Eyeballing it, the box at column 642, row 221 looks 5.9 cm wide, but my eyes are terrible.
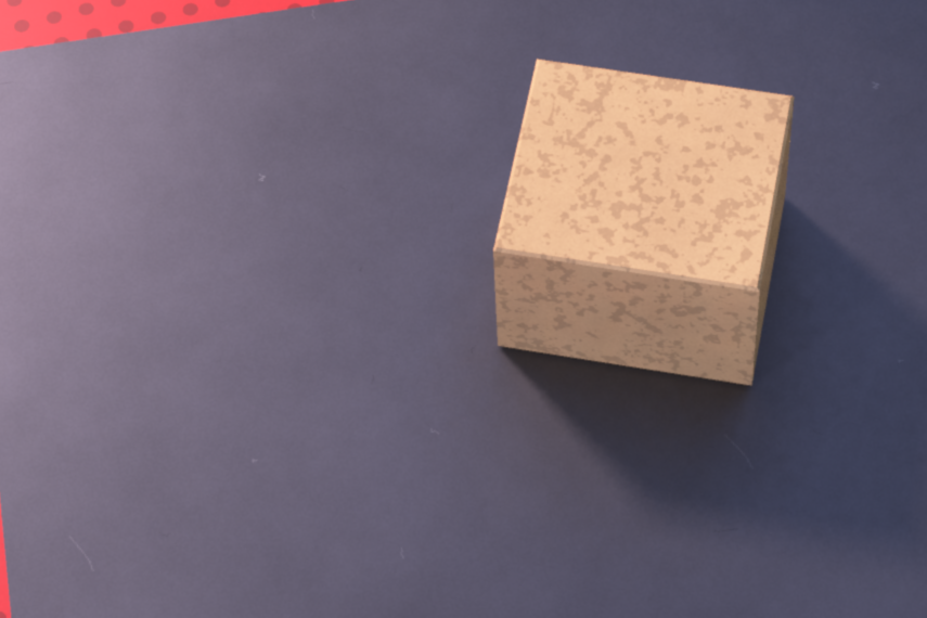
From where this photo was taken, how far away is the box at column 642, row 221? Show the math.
Real size ≈ 6.8 cm
Endpoints: (506, 199), (777, 241)
Apparent size = √((777 - 506)² + (241 - 199)²) = 274 px
Focal length ≈ 3350 px
Distance from the camera = focal length · real size / apparent size = 3350 · 6.8 / 274 = 83.1 cm
